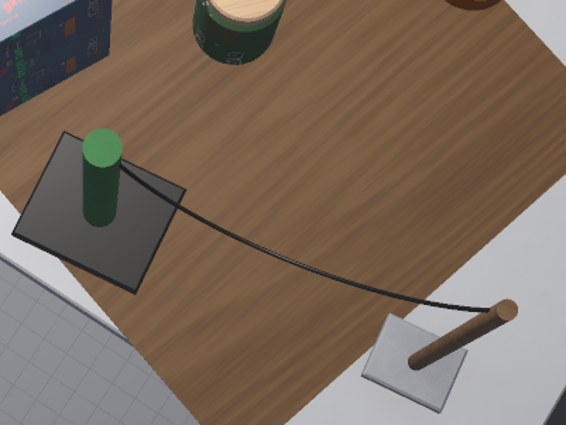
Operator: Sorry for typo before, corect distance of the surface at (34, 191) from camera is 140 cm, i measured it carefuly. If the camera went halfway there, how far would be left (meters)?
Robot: 0.7 meters.
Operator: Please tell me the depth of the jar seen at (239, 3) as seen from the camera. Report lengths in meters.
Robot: Approx. 1.34 meters.
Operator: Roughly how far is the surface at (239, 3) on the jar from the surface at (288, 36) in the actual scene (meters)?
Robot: Approx. 0.13 meters.
